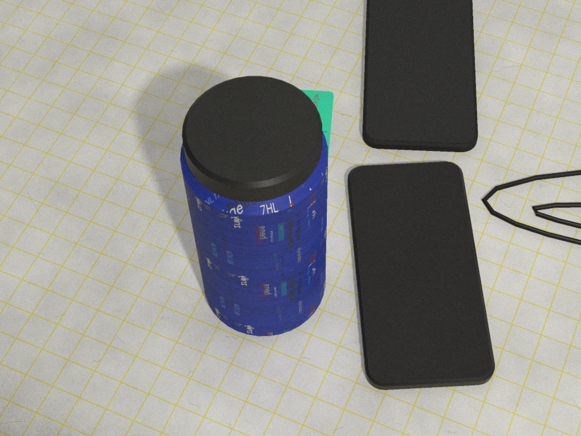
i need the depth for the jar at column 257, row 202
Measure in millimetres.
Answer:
462
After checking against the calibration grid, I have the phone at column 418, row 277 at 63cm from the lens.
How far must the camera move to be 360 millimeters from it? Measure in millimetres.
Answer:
270
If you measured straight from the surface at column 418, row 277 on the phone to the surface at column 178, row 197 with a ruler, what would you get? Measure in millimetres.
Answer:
167
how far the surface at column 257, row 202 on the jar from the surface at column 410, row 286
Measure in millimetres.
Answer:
164
